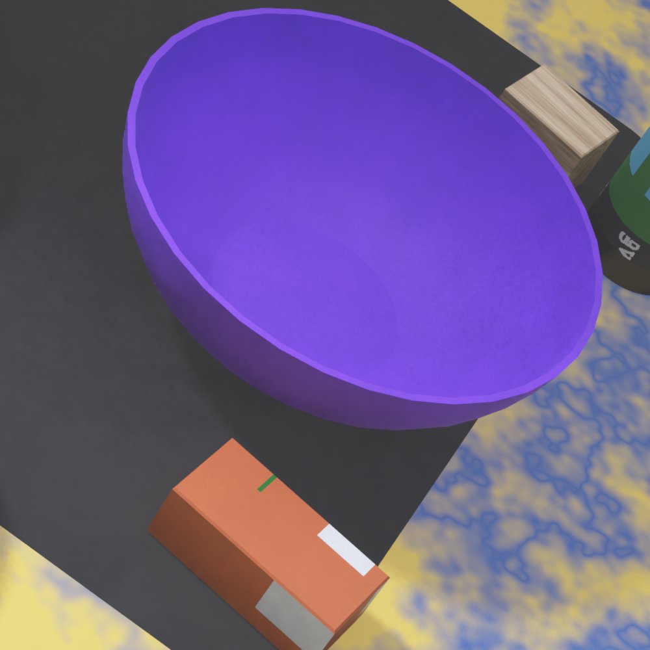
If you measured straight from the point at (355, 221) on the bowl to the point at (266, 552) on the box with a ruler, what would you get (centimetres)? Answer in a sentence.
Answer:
The distance from the point at (355, 221) on the bowl to the point at (266, 552) on the box is 20.3 cm.
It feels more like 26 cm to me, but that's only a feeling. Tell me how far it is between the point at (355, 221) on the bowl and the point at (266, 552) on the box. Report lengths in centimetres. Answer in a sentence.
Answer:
Between the point at (355, 221) on the bowl and the point at (266, 552) on the box, the distance is 20.3 cm.
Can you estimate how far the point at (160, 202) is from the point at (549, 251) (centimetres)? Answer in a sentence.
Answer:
The distance from the point at (549, 251) to the point at (160, 202) is 15.8 cm.
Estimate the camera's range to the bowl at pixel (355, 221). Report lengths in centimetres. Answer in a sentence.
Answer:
Measured from the camera, the bowl at pixel (355, 221) is 99.1 cm away.
